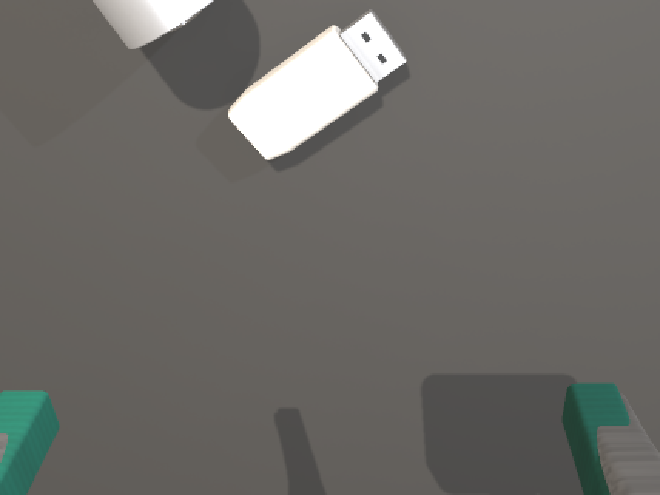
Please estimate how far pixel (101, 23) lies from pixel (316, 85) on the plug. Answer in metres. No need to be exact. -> Looks like 0.05 meters.
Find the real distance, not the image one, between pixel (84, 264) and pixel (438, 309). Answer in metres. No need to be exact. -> Somewhere around 0.1 meters.
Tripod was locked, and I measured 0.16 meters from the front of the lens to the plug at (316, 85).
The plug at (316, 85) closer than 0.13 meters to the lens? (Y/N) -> N
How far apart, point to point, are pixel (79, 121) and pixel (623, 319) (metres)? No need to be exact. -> It comes to 0.16 meters.
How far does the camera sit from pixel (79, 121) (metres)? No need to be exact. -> That's 0.17 meters.
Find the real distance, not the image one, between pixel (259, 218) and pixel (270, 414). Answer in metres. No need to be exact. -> It comes to 0.07 meters.
